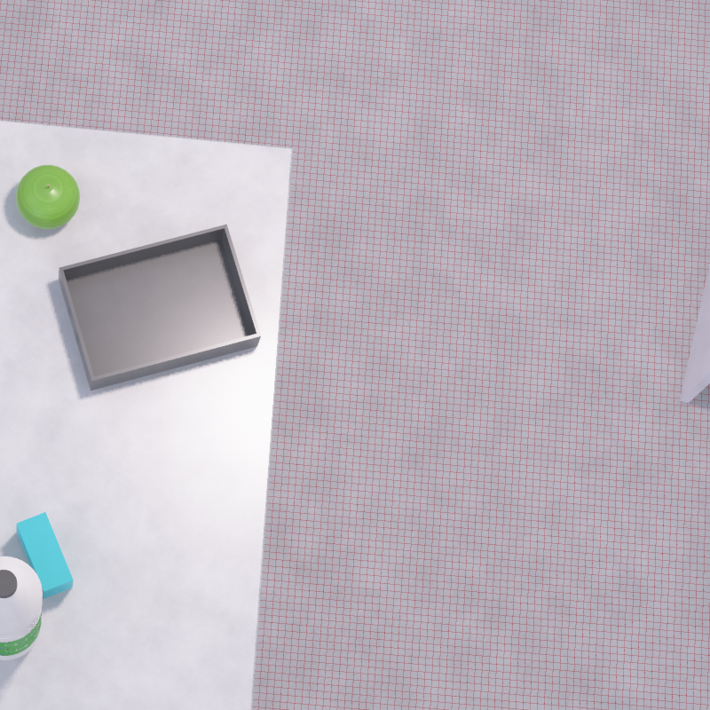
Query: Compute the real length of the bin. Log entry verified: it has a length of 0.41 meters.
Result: 0.41 meters
